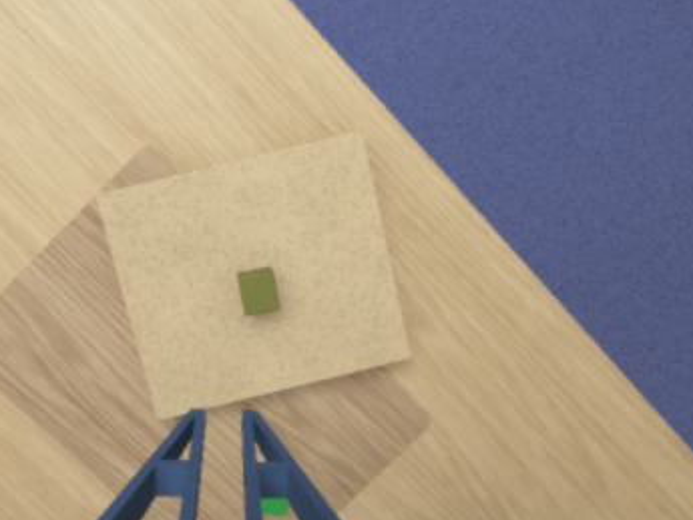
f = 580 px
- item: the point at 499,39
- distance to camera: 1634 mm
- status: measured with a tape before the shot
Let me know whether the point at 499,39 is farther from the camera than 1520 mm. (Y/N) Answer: Y
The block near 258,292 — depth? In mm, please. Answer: roughly 525 mm
